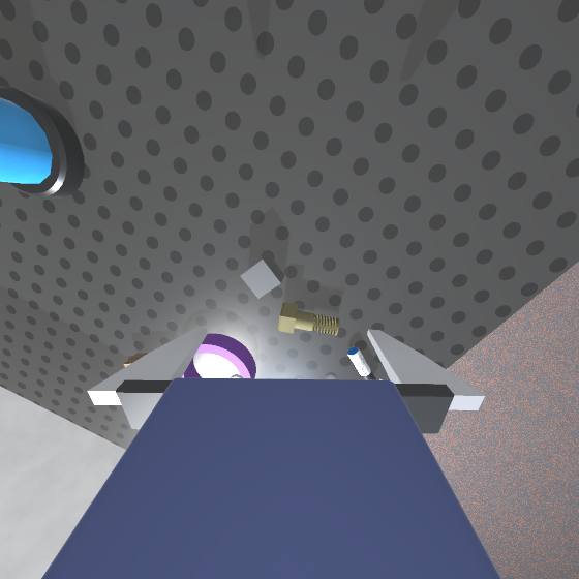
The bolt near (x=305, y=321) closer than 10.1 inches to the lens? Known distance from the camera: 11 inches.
No

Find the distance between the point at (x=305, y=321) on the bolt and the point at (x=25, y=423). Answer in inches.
29.1 inches

